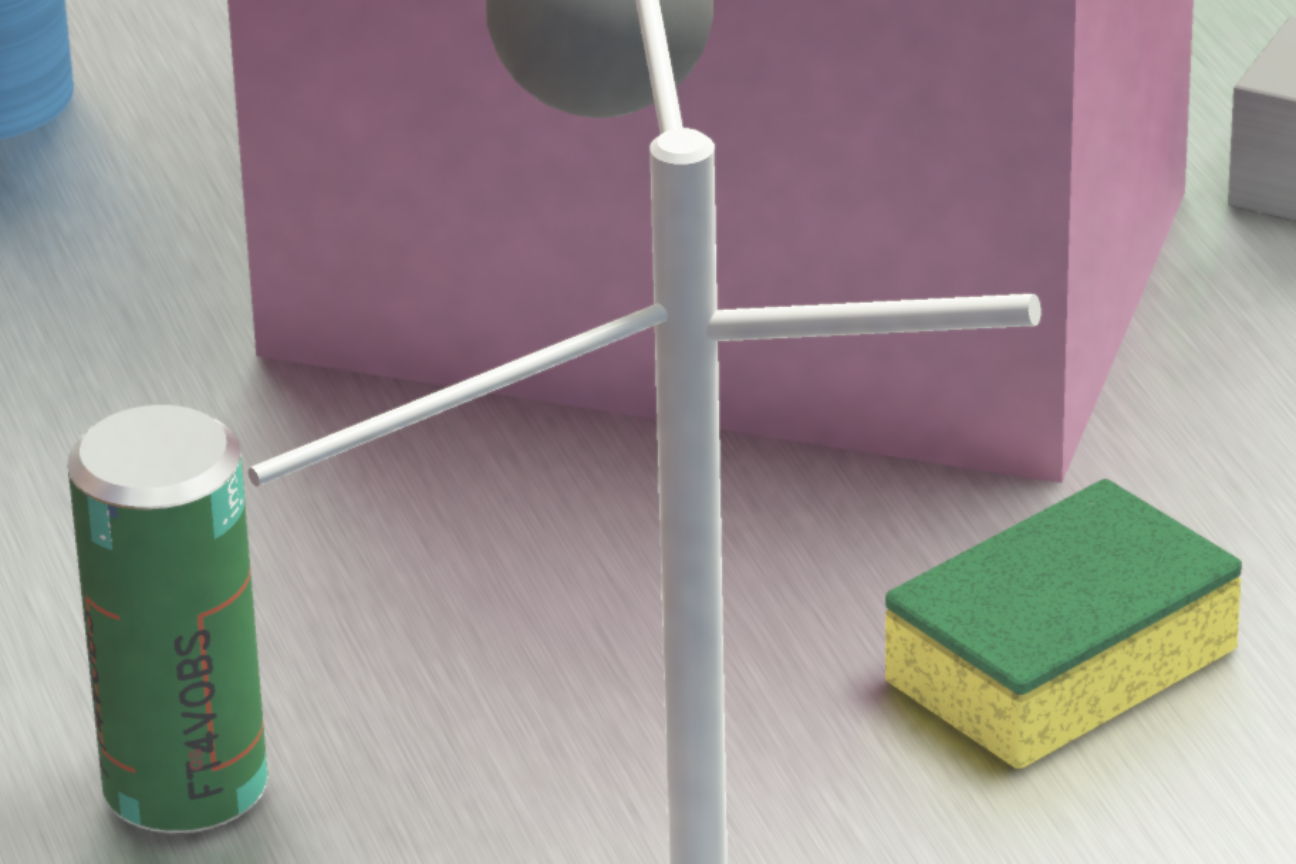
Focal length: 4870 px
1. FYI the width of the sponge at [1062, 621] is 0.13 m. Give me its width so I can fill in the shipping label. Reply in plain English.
In reality, the sponge at [1062, 621] is 0.13 m wide.
